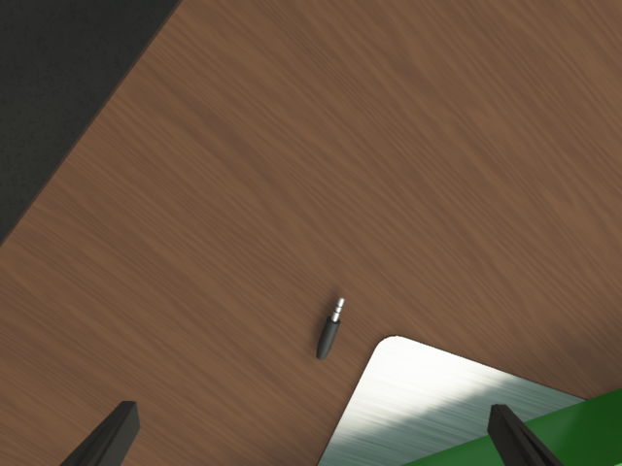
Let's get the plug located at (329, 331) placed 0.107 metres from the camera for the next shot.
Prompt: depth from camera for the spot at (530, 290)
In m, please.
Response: 0.214

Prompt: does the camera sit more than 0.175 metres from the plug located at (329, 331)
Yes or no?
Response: Yes.

